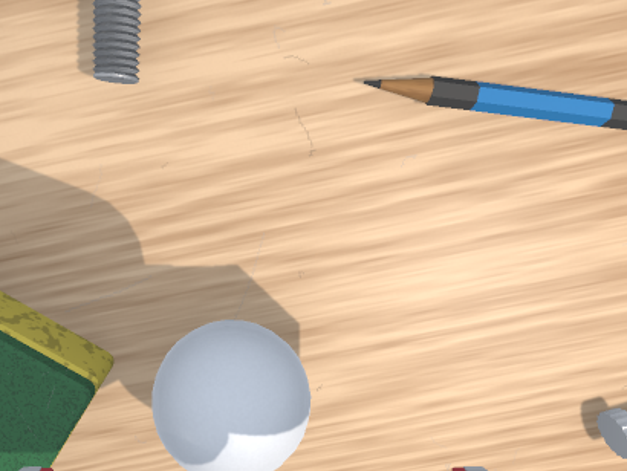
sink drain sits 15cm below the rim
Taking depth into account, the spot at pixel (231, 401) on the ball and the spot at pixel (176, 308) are 5cm apart.
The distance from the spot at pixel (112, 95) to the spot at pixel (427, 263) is 10cm.
